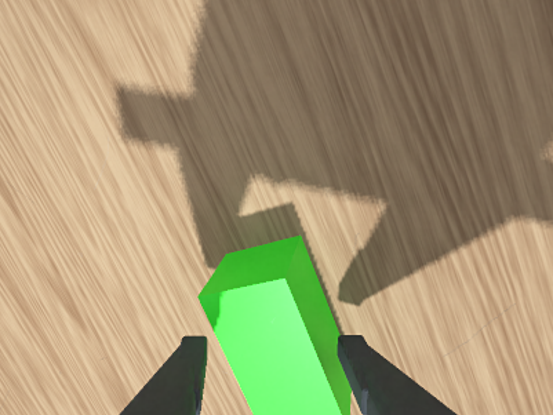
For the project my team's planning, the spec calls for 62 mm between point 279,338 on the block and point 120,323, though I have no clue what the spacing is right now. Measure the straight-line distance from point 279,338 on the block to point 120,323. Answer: 86 mm
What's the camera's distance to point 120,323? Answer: 175 mm
